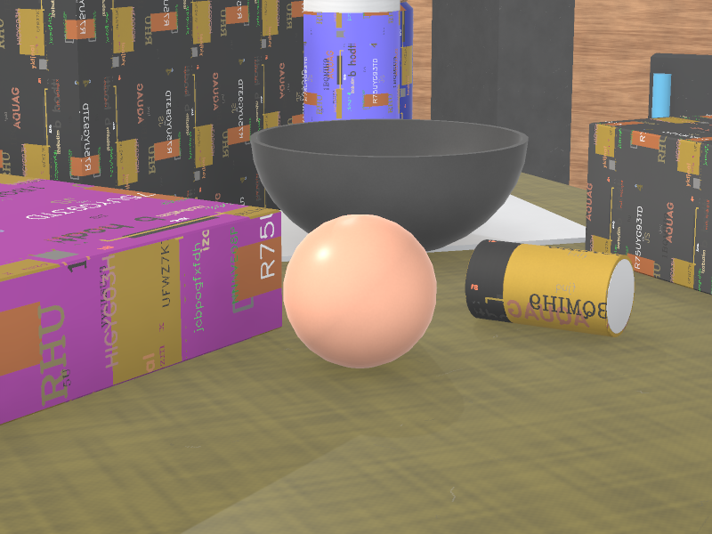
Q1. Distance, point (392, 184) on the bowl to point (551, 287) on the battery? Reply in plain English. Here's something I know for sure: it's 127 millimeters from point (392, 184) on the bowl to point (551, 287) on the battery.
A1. 127 millimeters

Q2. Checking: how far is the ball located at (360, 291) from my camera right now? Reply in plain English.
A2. That's 559 millimeters.

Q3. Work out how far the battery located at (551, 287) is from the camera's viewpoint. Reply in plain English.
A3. The camera is 628 millimeters from the battery located at (551, 287).

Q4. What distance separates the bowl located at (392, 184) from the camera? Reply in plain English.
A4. Depth: 730 millimeters.

